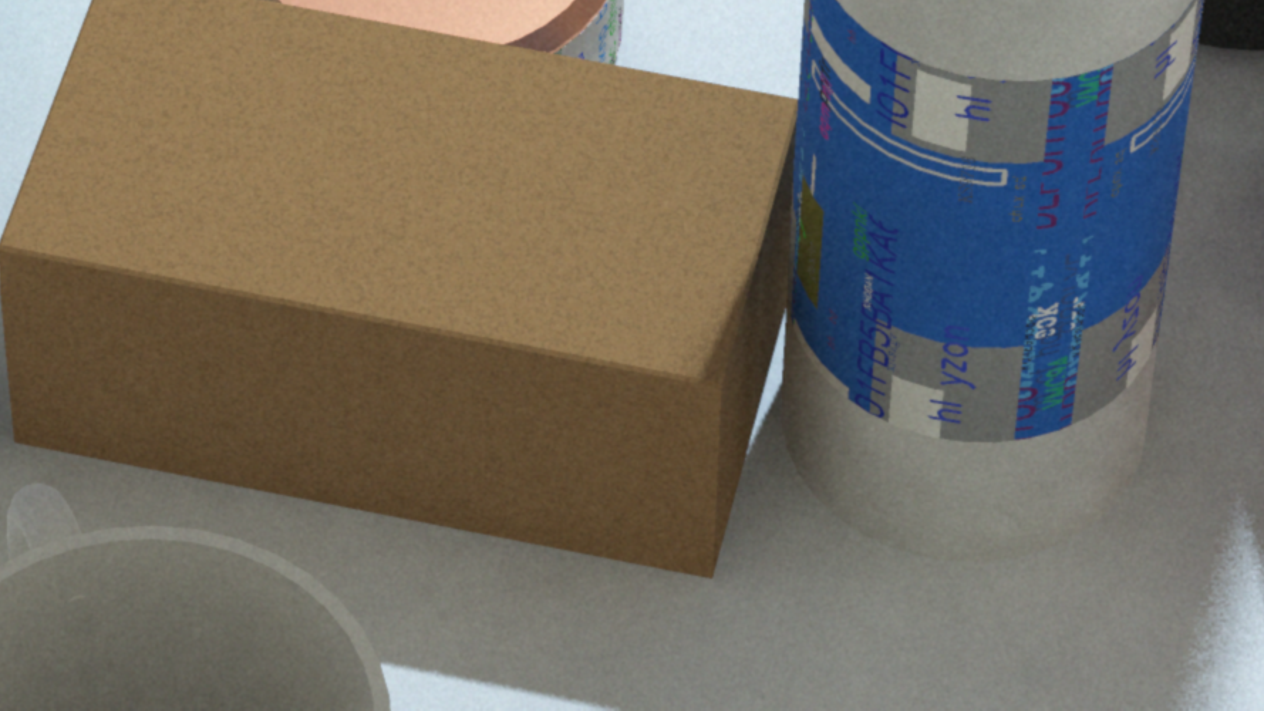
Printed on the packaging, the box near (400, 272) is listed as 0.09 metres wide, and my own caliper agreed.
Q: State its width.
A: 0.09 metres
